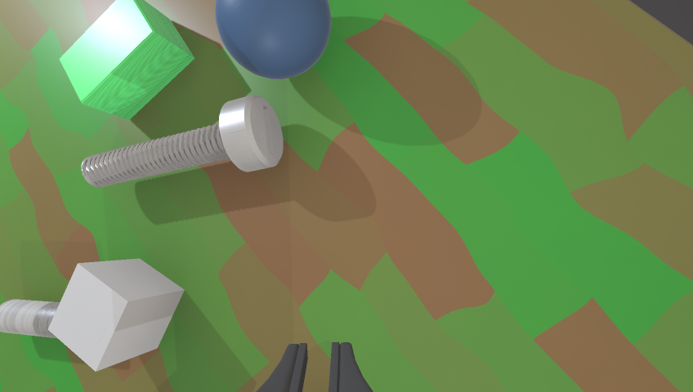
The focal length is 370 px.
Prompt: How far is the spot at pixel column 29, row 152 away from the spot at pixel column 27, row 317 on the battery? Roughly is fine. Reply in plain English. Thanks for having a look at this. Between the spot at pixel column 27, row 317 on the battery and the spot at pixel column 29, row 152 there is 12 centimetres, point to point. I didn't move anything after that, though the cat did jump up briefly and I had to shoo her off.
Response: I get 12 centimetres.

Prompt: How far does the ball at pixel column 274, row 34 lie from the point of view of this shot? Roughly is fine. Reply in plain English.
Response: That's 16 centimetres.

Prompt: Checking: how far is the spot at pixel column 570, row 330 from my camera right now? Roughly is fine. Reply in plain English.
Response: The camera is 16 centimetres from the spot at pixel column 570, row 330.

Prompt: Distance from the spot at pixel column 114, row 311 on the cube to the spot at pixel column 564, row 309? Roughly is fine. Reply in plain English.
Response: I get 21 centimetres.

